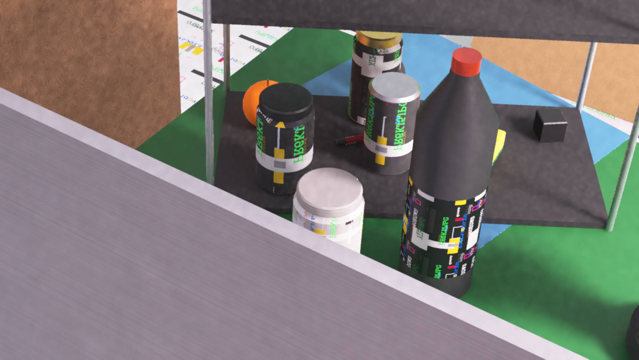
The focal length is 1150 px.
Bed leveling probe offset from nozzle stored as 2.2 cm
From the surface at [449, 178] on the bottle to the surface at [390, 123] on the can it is 24 cm.
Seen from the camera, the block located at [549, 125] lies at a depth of 154 cm.
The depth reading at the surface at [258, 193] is 145 cm.
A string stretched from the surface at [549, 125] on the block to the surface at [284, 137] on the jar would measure 38 cm.
